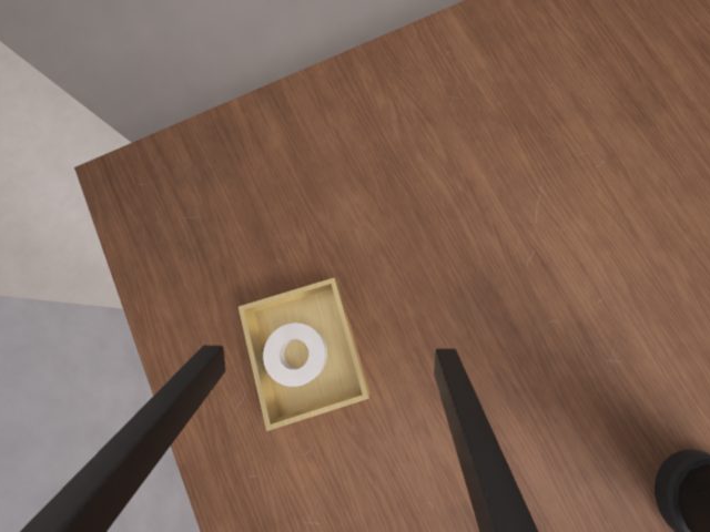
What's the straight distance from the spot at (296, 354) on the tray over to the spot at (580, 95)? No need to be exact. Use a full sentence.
Taking depth into account, the spot at (296, 354) on the tray and the spot at (580, 95) are 48 cm apart.
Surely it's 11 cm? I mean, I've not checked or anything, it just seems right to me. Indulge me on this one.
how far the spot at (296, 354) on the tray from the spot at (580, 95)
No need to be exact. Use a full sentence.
A string stretched from the spot at (296, 354) on the tray to the spot at (580, 95) would measure 48 cm.
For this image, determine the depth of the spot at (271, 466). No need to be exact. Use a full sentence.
Along the camera's viewing axis, the spot at (271, 466) is 38 cm out.
